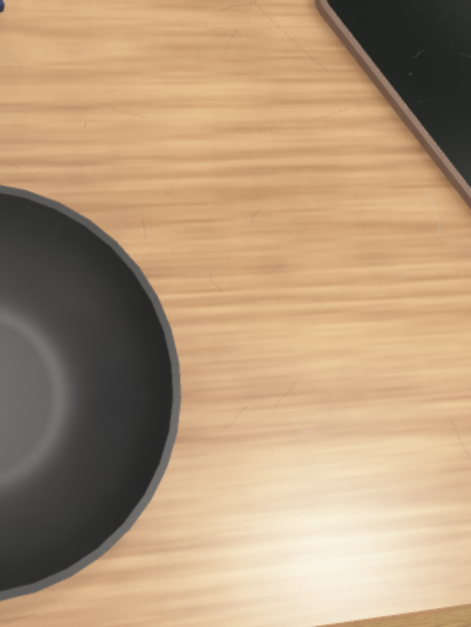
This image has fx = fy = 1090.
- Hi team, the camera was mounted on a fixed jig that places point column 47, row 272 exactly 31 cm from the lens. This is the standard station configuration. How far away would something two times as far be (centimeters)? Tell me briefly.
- Going by the figure you gave, it's 62 cm.
